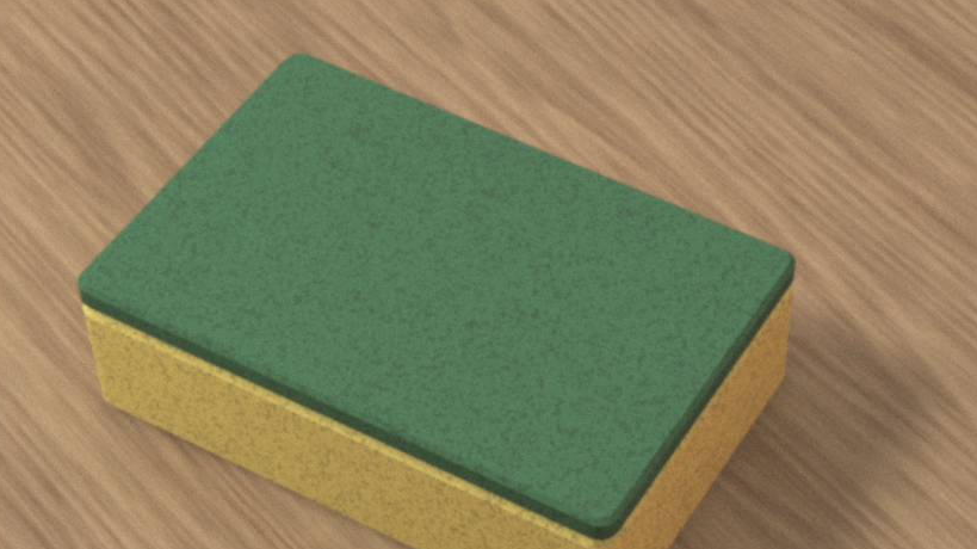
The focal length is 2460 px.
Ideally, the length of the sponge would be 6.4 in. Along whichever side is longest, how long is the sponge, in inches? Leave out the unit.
4.7

